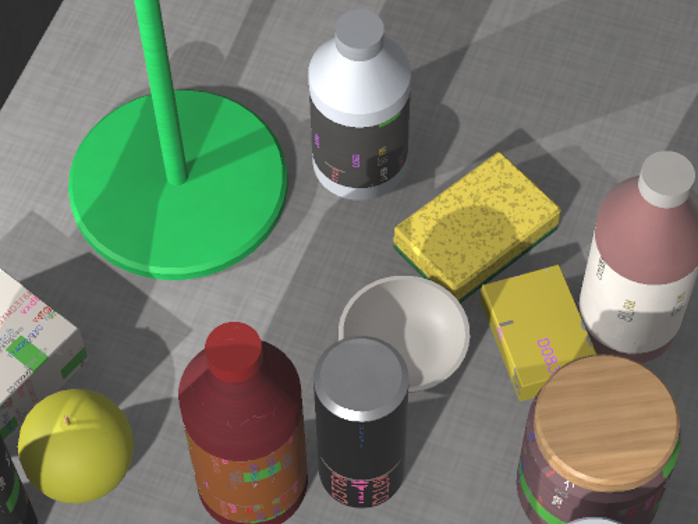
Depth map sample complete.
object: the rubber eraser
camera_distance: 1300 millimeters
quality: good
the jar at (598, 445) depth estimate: 978 millimeters.
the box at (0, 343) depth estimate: 1079 millimeters.
